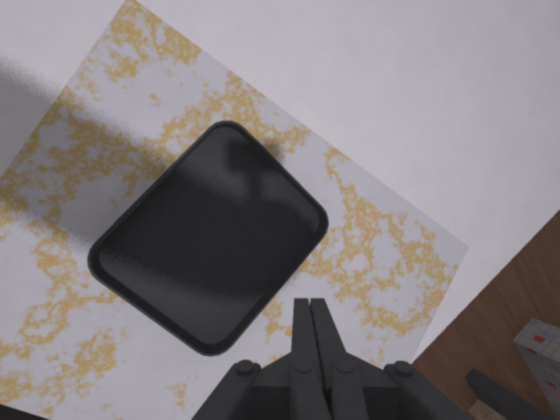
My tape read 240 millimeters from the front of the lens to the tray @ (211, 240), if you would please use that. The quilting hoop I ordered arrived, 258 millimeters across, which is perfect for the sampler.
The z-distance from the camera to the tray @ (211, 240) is 240 millimeters.
